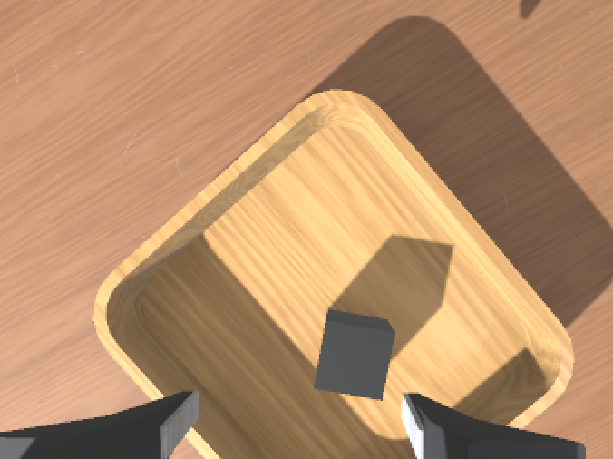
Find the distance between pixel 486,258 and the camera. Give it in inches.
Looks like 8.4 in.
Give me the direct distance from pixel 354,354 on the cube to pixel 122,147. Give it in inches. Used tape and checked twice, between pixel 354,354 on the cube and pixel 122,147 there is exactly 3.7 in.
I'll go with the given 3.7 in.
